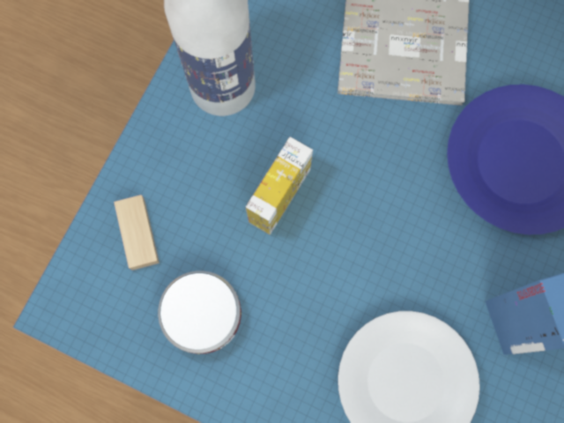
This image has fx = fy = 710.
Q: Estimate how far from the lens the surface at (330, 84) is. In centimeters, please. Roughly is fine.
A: 83 cm
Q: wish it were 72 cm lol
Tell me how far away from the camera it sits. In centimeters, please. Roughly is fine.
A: 83 cm
